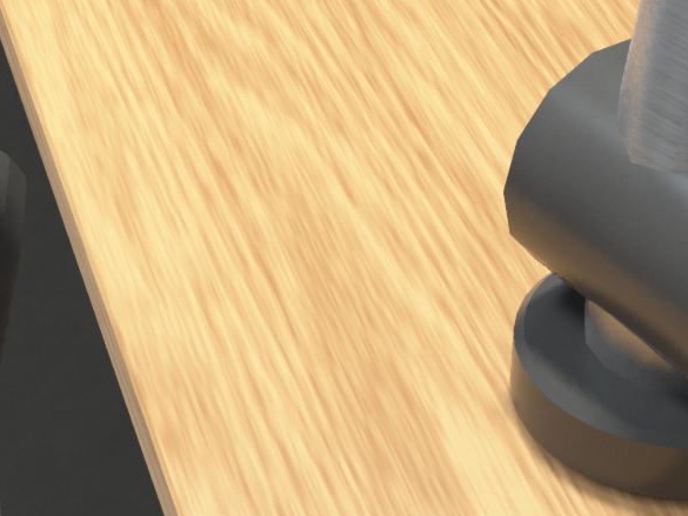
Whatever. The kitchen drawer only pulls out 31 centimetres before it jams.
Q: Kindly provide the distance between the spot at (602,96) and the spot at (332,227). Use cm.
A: About 20.6cm.
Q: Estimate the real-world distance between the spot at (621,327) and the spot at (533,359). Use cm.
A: ~4.2cm
